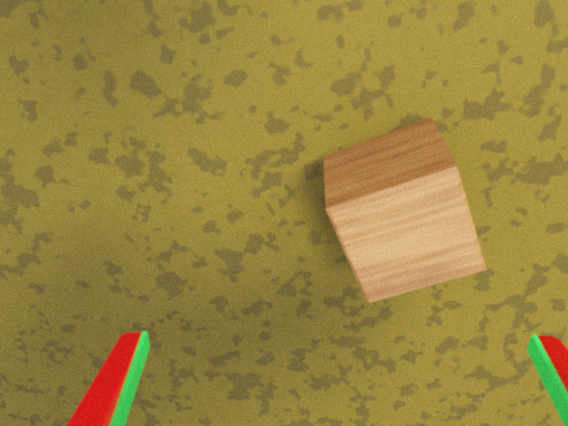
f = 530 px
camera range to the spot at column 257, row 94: 19 centimetres
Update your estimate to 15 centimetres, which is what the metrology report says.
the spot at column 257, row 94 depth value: 15 centimetres
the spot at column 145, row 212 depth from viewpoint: 17 centimetres
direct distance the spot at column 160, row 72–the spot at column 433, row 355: 14 centimetres
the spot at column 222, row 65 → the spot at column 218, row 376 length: 13 centimetres
